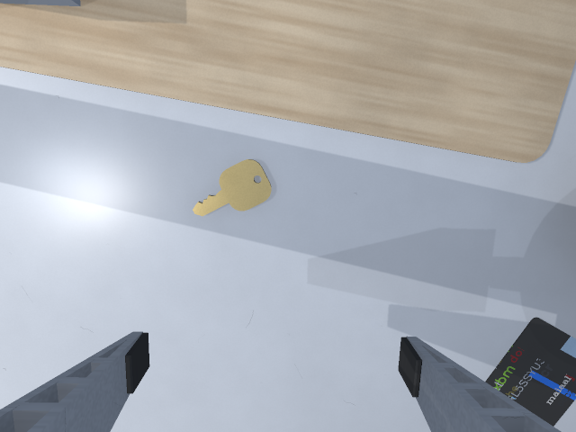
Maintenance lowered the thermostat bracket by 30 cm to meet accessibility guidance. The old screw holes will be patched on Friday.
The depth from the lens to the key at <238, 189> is 18.1 cm.
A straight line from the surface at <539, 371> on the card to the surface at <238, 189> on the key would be 20.4 cm long.
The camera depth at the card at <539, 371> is 20.7 cm.
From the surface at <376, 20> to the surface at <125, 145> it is 13.9 cm.
